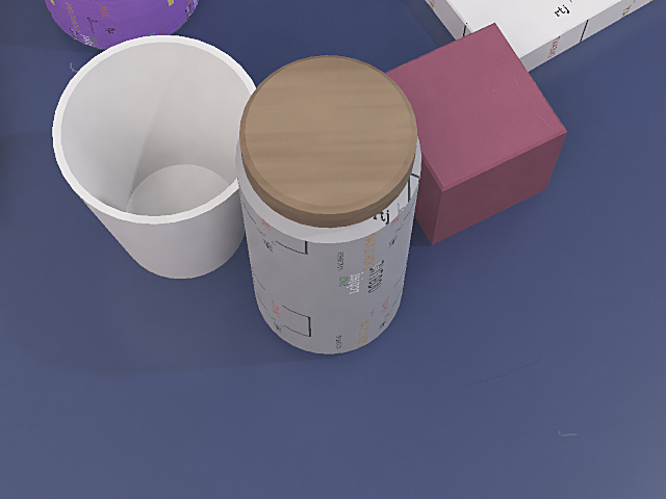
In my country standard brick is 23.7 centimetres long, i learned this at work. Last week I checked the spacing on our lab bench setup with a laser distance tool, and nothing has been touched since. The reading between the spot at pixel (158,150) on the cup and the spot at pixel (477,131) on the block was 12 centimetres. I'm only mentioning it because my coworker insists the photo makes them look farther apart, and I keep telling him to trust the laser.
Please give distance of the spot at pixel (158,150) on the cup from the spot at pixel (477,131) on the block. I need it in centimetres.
12 centimetres
